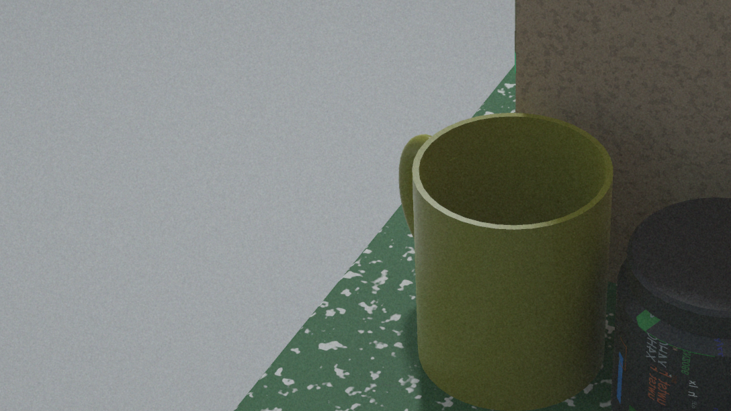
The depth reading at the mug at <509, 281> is 789 millimetres.
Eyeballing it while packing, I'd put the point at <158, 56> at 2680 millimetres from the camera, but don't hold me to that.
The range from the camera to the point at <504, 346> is 812 millimetres.
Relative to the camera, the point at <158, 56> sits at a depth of 2479 millimetres.
